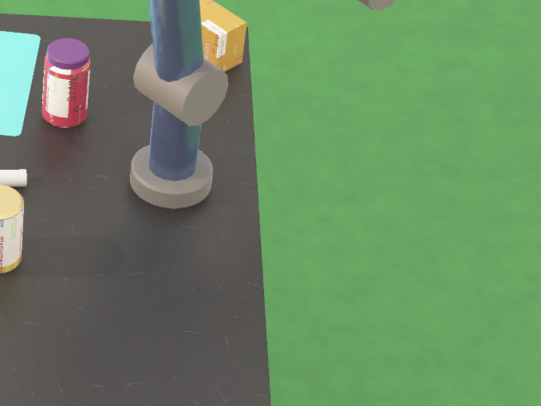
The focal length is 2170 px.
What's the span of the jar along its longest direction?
0.14 m.
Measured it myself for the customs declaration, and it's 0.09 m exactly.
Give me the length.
0.09 m.
